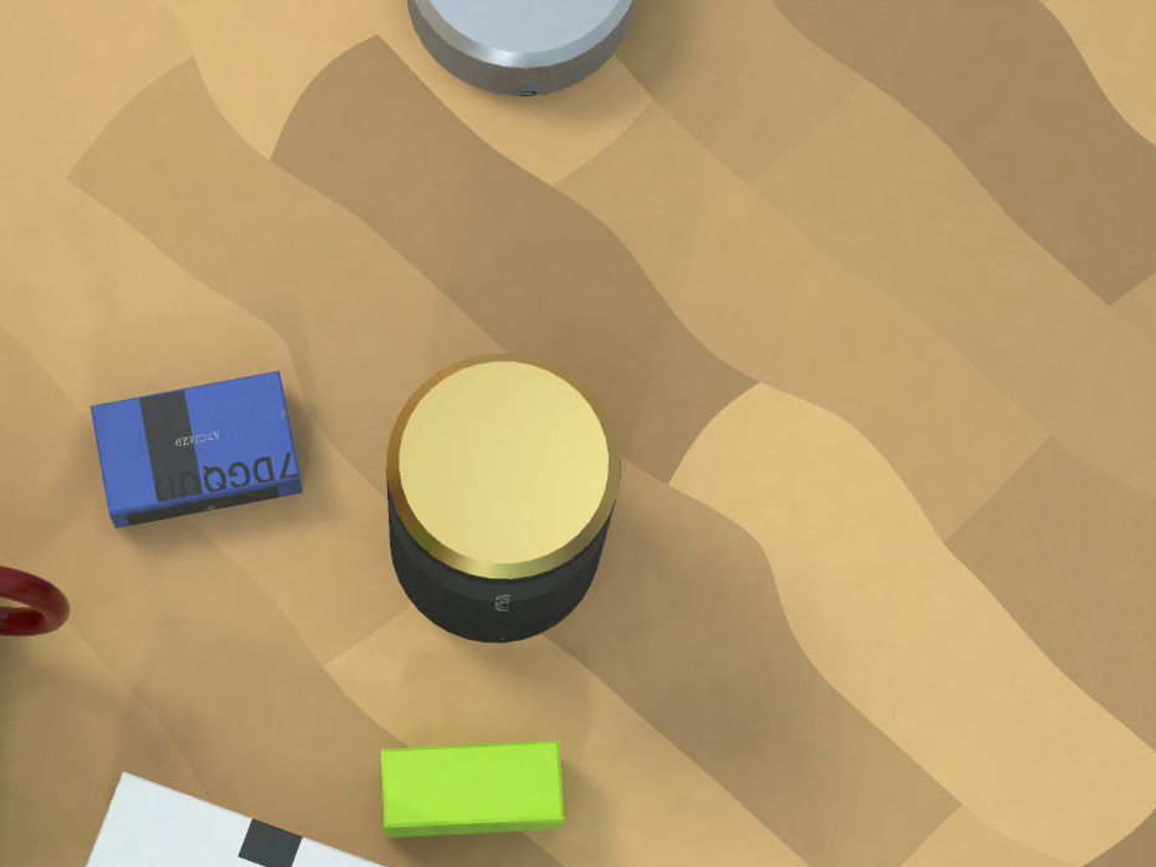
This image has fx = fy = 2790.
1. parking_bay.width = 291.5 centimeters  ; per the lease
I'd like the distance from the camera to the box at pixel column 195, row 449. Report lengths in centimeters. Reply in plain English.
In camera coordinates, the box at pixel column 195, row 449 has a depth of 97 centimeters.
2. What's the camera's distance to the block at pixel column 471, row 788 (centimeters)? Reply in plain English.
The z-distance from the camera to the block at pixel column 471, row 788 is 93.4 centimeters.
